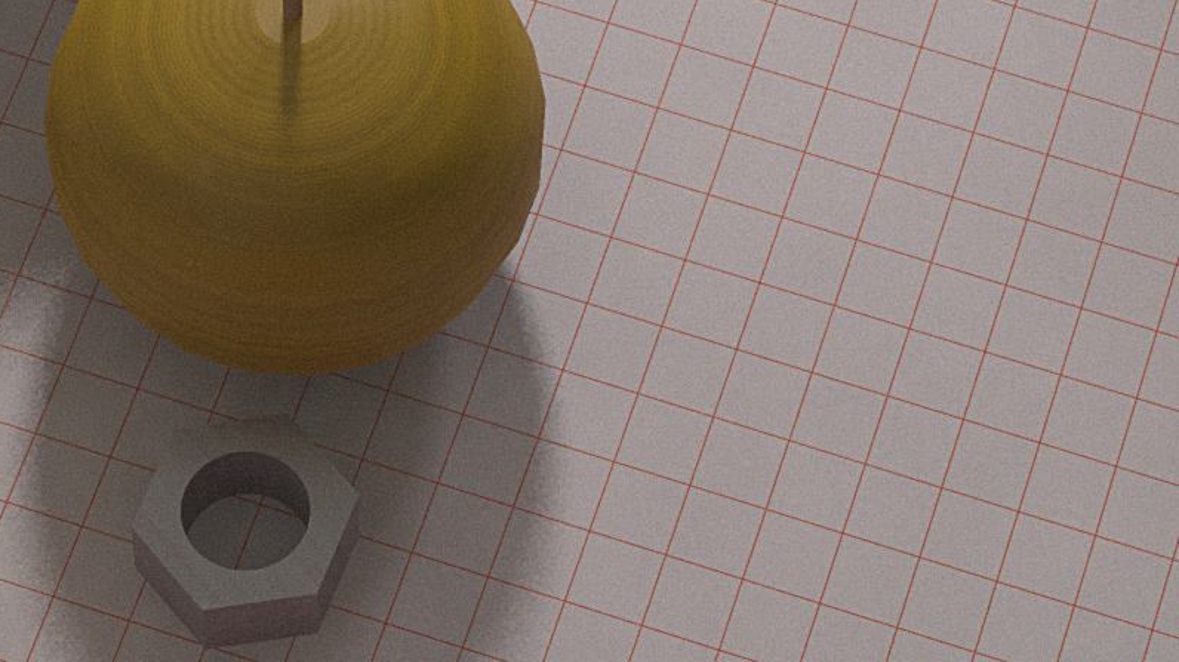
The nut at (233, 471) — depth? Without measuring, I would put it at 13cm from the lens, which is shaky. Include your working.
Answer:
Actual size ~ 2.9 cm
Edge pixels: (134, 547), (358, 515)
Size in the image = sqrt((358 - 134)**2 + (547 - 515)**2) = 226 px
Focal length ~ 4900 px
Distance = focal length * actual size / size in the image = 4900 * 2.9 / 226 = 62.9 cm
